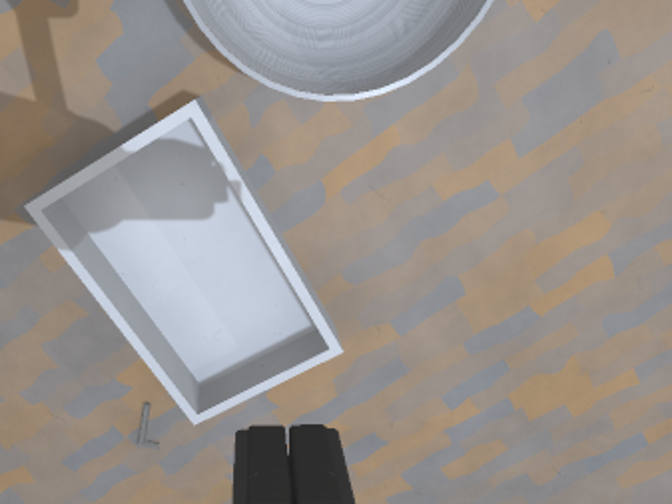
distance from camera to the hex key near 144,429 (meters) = 0.394
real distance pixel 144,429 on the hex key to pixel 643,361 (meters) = 0.411
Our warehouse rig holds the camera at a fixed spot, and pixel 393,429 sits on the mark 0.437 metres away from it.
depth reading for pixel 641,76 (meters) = 0.369
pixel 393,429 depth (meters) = 0.437
